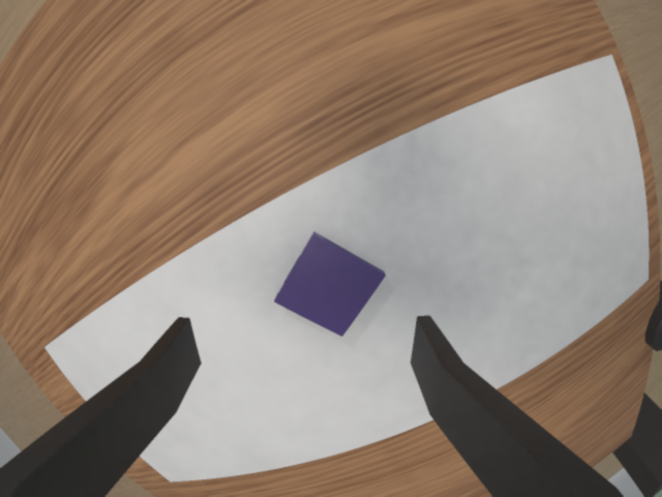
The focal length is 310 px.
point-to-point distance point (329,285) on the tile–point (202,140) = 13 cm.
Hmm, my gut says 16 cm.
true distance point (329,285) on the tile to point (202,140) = 13 cm.
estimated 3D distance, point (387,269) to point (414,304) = 4 cm.
